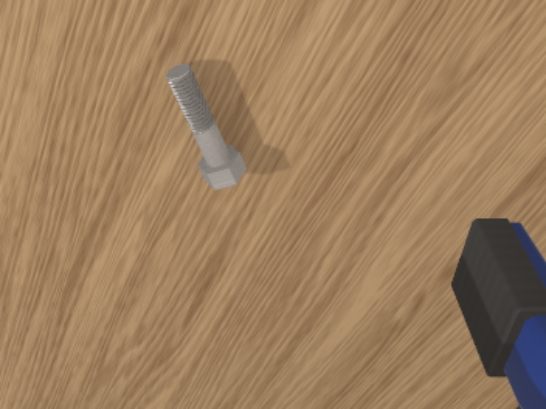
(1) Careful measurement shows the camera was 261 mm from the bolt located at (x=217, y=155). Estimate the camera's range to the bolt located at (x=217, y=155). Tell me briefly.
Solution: The camera is 261 mm from the bolt located at (x=217, y=155).
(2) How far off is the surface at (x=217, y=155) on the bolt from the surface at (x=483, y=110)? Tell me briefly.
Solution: It comes to 102 mm.
